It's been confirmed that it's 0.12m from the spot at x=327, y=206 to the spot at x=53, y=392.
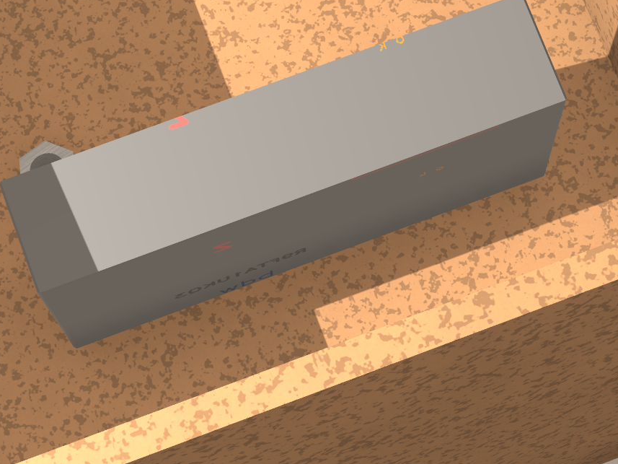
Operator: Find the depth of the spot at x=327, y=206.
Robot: 0.695m.
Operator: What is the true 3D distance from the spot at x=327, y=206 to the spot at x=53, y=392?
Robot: 0.12m.
